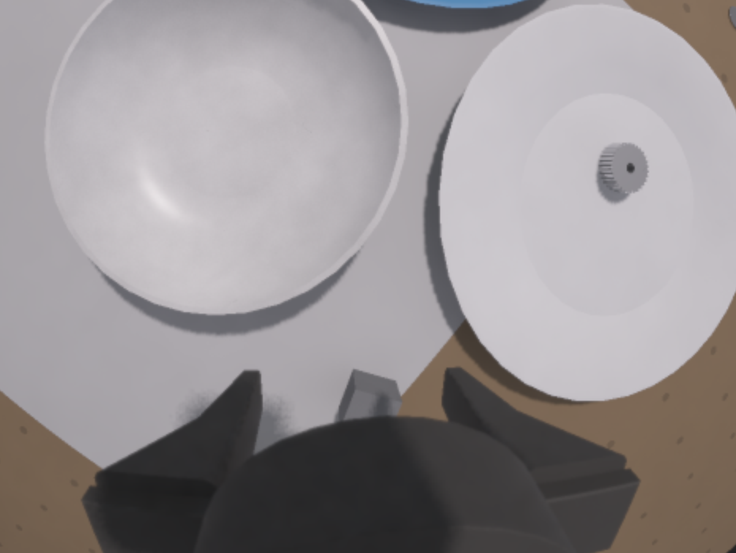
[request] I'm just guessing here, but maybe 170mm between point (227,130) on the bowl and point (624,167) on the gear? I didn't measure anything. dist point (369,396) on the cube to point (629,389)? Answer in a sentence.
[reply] The 3D distance between point (369,396) on the cube and point (629,389) comes to 170mm.
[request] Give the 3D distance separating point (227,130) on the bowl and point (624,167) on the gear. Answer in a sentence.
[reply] As the crow flies, point (227,130) on the bowl to point (624,167) on the gear is 218mm.
